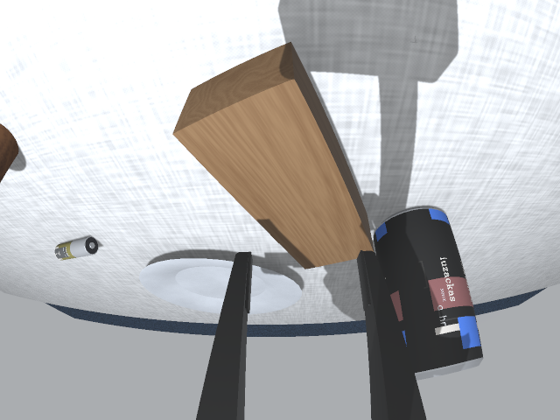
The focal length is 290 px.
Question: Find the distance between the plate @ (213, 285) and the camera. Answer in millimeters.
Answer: 324 millimetres

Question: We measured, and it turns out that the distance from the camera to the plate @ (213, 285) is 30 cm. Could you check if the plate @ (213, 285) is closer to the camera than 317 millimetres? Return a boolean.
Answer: true

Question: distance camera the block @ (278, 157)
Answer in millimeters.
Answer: 109 millimetres

